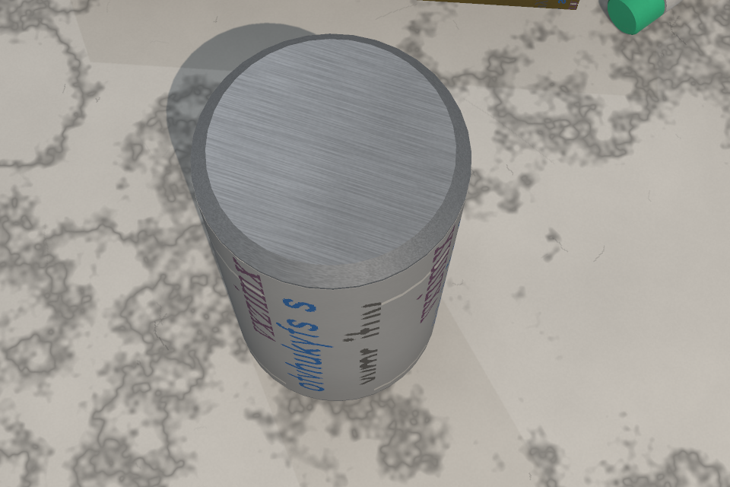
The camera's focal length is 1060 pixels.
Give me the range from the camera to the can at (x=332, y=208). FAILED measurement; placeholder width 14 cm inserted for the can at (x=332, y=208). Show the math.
True size ≈ 6.4 cm
Edges: (192, 180), (453, 246)
Size in the image = sqrt((453 - 192)^2 + (246 - 180)^2) = 269 px
Distance from the camera = focal length * true size / size in the image = 1060 * 6.4 / 269 = 25.2 cm
